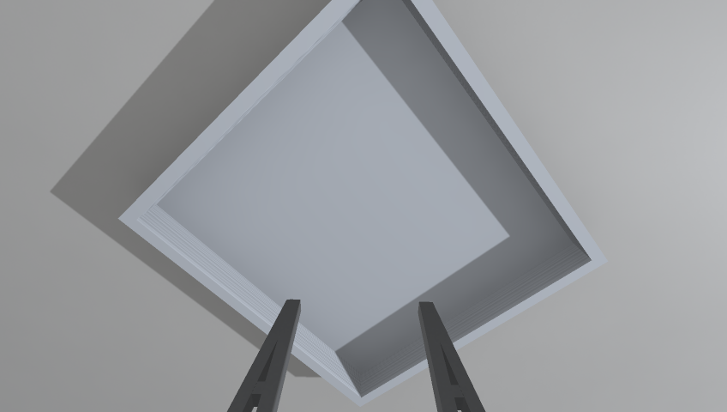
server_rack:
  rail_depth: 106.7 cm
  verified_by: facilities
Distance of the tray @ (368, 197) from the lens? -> About 18.1 cm
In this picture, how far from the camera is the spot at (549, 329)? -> About 22.3 cm
